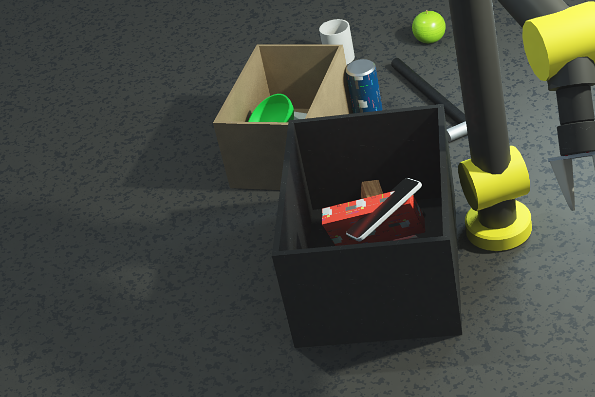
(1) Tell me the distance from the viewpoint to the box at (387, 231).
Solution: 7.4 feet
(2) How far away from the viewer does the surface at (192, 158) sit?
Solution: 9 feet
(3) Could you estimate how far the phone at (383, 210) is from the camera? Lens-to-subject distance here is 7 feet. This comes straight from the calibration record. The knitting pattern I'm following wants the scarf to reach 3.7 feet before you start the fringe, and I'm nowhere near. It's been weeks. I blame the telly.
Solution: 7 feet
